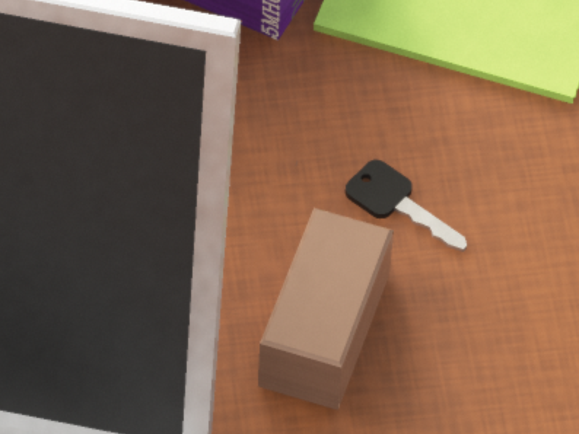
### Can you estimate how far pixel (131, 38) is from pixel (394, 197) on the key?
Somewhere around 24.5 centimeters.

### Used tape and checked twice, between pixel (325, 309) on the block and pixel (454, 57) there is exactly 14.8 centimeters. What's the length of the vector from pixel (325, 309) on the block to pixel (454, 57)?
It's 14.8 centimeters.

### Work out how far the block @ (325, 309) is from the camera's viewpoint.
The camera is 121.3 centimeters from the block @ (325, 309).

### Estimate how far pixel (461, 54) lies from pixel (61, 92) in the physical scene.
Straight line: 27.7 centimeters.

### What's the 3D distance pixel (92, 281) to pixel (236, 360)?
I get 11.3 centimeters.

